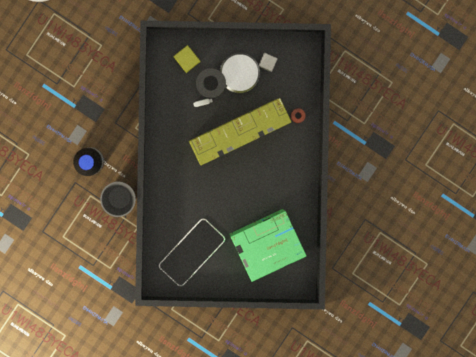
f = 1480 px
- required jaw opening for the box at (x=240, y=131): 5 centimeters.
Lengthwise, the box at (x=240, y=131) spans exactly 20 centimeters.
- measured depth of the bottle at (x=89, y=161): 299 centimeters.
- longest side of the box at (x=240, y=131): 20 centimeters.
